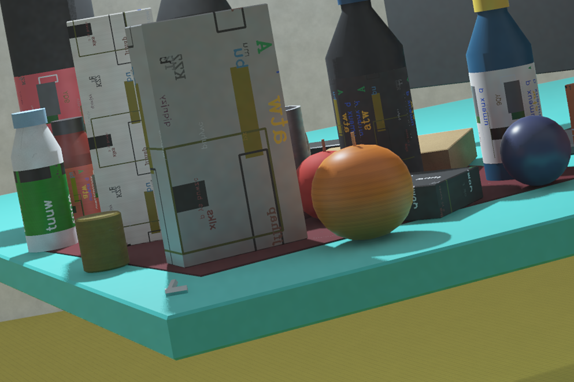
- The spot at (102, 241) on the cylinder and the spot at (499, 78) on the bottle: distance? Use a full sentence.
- The segment joining the spot at (102, 241) on the cylinder and the spot at (499, 78) on the bottle has a length of 36.3 cm.
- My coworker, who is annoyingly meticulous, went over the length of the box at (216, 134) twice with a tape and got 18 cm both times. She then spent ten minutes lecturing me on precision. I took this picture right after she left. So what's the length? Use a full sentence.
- The overall length of the box at (216, 134) works out to 18 cm.
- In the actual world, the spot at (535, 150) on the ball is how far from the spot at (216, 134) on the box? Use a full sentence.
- The spot at (535, 150) on the ball and the spot at (216, 134) on the box are 25.7 cm apart.
